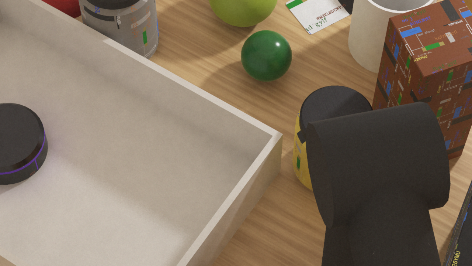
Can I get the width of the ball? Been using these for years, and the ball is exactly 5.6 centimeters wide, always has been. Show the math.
True span = 5.6 cm (from the question)
So the width is 5.6 cm.
